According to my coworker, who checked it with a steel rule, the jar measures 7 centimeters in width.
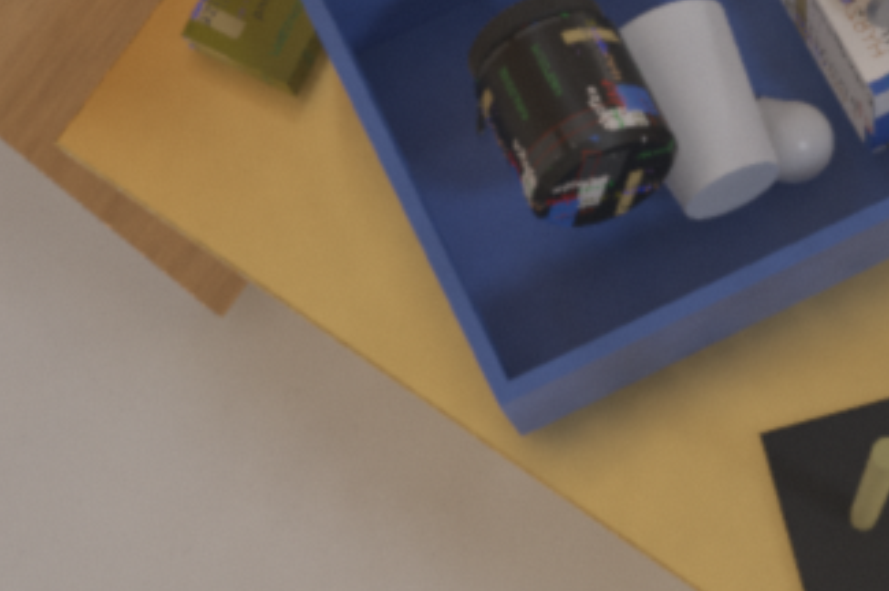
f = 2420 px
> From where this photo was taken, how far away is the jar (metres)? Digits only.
1.07
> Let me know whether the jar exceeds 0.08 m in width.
No
